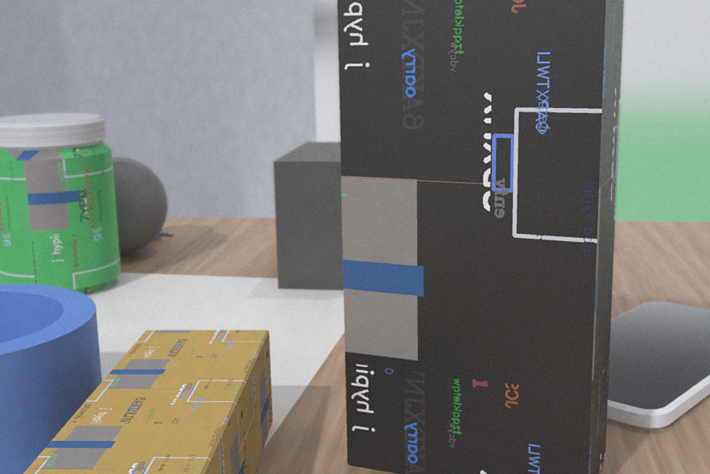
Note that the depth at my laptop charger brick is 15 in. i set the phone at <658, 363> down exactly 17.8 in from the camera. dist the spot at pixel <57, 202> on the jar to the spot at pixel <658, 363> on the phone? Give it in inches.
14.5 in.
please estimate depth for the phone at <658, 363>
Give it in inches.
17.8 in.
